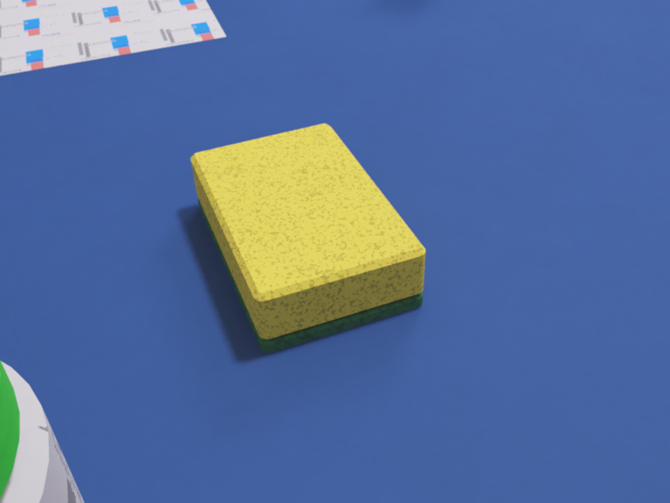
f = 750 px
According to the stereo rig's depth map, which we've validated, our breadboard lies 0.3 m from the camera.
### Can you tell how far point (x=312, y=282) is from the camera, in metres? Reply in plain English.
The depth is 0.26 m.

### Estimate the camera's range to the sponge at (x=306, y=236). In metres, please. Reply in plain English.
That's 0.27 m.

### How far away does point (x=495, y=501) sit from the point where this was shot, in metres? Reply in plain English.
I'd estimate 0.22 m.

